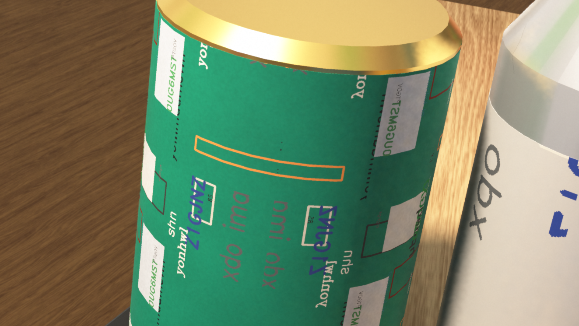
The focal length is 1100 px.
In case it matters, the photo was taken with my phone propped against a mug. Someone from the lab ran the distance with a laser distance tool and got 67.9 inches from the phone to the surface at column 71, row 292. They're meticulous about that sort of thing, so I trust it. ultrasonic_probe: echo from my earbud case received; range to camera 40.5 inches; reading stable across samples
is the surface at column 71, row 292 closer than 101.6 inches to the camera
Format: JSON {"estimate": true}
